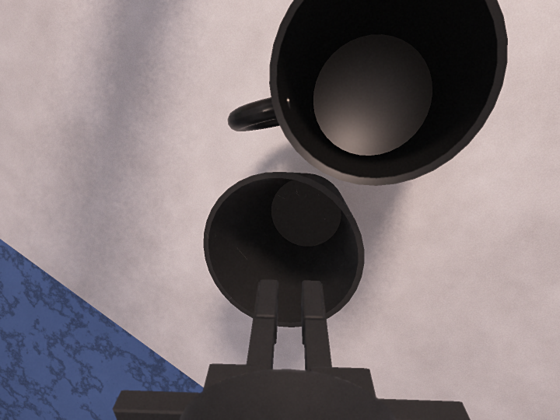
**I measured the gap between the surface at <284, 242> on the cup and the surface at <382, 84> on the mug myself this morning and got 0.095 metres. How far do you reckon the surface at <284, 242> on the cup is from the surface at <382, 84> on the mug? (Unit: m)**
0.095 metres

